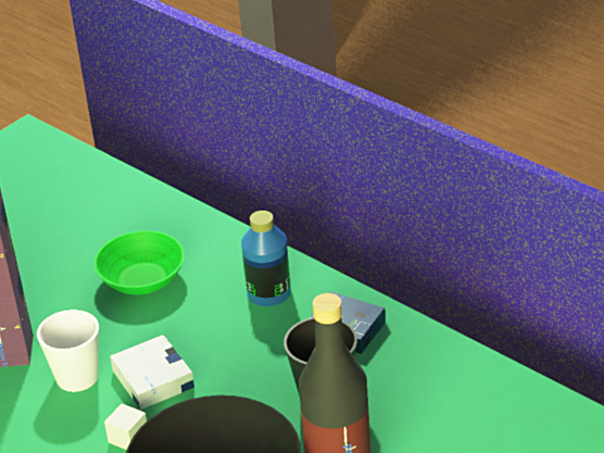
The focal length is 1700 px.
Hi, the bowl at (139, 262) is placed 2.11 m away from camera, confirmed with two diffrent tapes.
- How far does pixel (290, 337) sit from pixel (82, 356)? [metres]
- 0.24 m.
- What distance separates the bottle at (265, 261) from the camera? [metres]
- 1.99 m.
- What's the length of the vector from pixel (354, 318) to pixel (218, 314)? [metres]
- 0.17 m.
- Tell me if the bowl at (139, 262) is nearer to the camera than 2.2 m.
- Yes.
